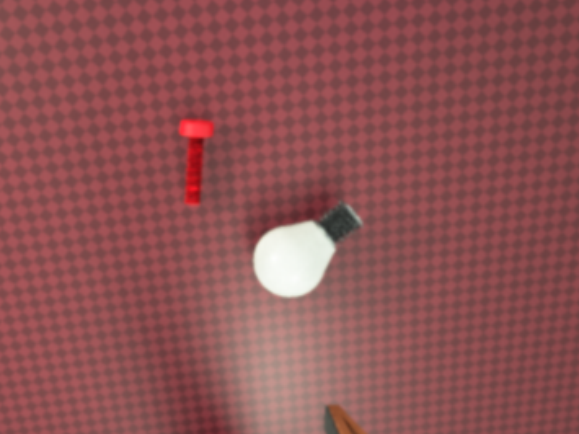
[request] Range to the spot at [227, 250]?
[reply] 37.5 centimeters
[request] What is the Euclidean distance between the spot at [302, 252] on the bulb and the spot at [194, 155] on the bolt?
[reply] 9.9 centimeters
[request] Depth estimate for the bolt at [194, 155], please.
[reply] 33.3 centimeters
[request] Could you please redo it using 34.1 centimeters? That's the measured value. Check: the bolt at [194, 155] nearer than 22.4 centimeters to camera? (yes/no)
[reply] no
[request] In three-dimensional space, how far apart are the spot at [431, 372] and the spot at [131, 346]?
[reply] 26.2 centimeters
